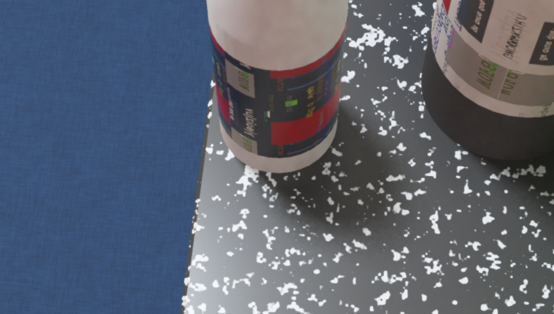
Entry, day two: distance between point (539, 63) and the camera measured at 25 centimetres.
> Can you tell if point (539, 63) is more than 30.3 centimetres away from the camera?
No.
